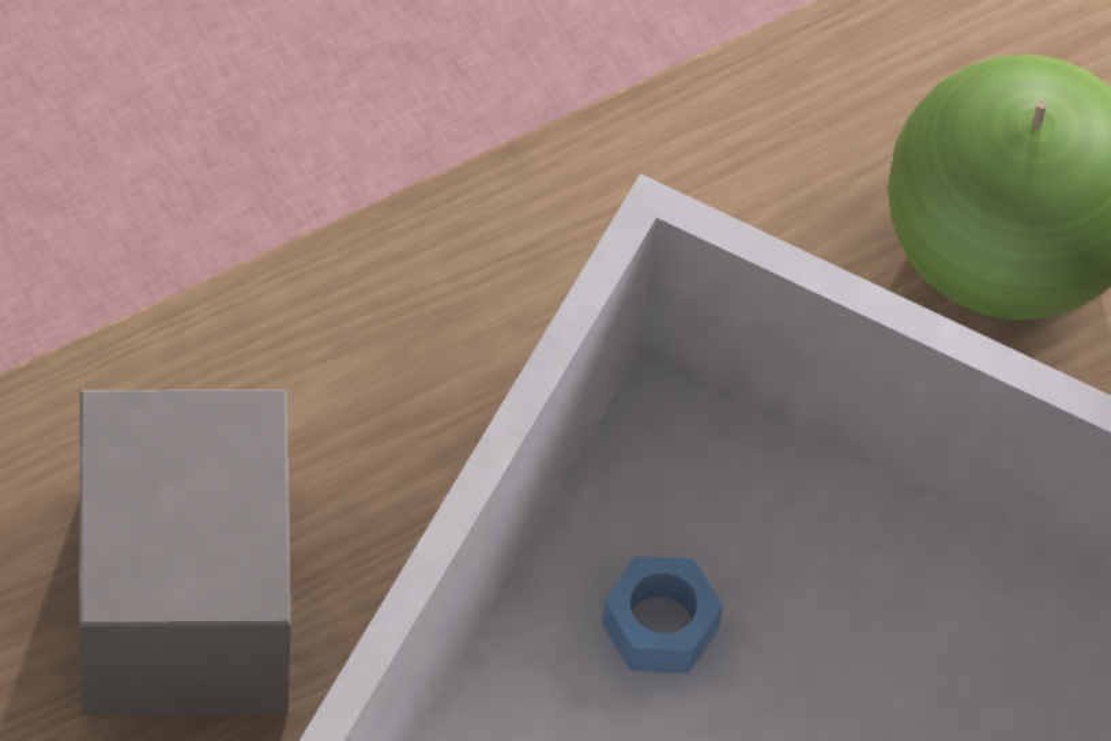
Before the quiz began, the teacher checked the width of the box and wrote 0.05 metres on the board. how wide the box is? 0.05 metres
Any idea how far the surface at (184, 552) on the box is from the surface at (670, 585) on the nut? It comes to 0.13 metres.
